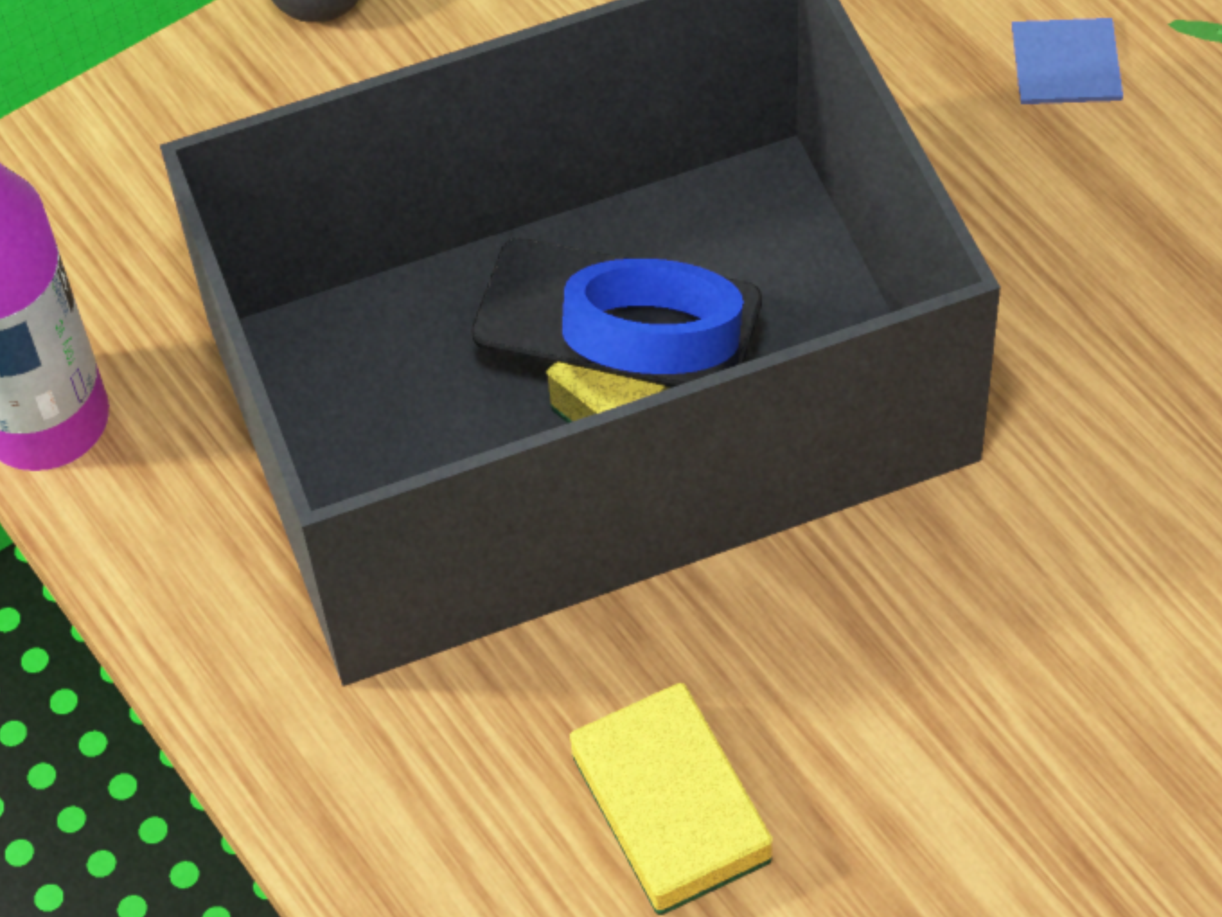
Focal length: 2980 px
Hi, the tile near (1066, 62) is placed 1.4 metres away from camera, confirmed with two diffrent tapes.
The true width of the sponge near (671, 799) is 0.05 metres.
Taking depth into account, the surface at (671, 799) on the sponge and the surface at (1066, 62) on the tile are 0.43 metres apart.
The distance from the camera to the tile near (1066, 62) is 1.4 metres.
